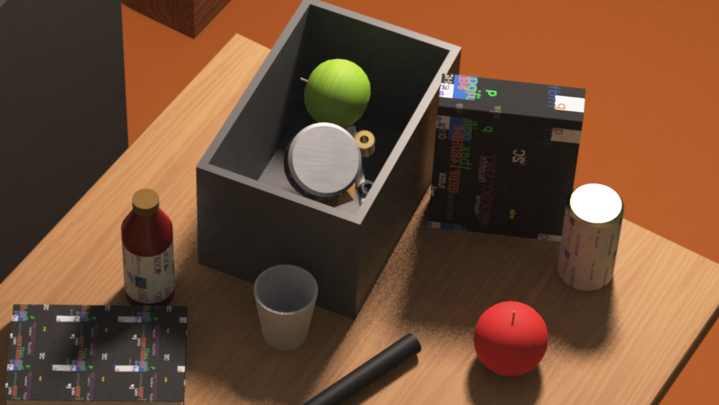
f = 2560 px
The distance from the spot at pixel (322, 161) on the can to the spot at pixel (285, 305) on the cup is 0.17 m.
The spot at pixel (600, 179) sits 4.27 m from the camera.
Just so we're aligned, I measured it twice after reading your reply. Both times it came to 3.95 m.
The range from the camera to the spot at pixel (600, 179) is 3.95 m.
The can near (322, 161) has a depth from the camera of 2.67 m.
